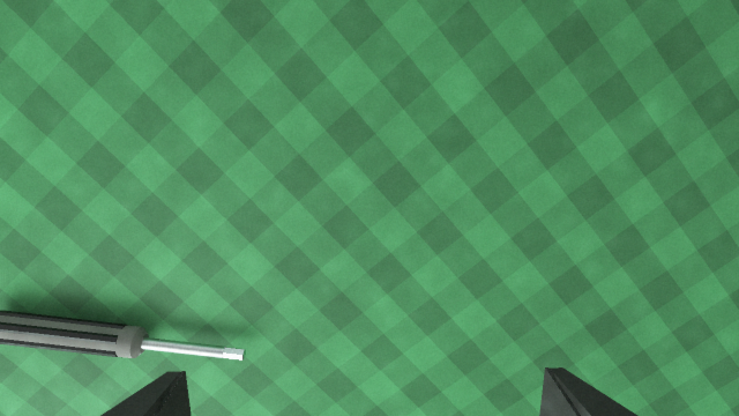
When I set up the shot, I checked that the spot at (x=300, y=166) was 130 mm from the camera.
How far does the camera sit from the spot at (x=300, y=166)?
130 mm

